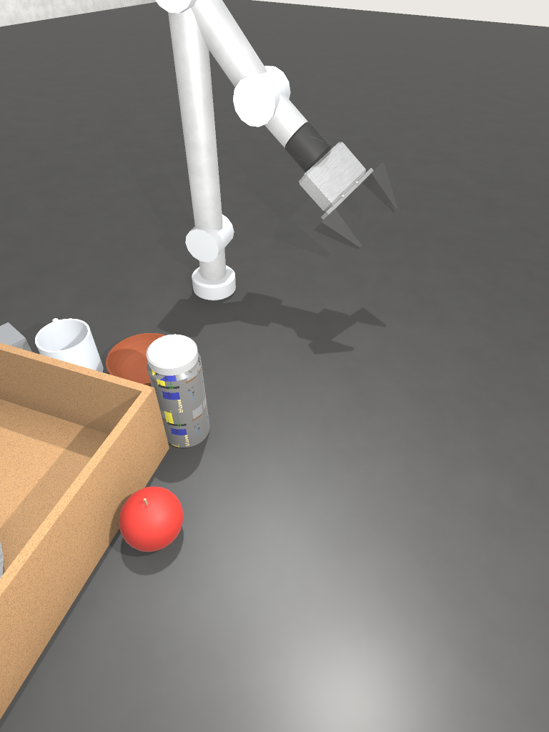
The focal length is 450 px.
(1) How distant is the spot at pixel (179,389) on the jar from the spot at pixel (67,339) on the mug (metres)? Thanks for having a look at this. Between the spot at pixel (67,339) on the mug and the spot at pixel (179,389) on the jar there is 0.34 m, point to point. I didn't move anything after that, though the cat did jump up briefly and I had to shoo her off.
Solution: 0.34
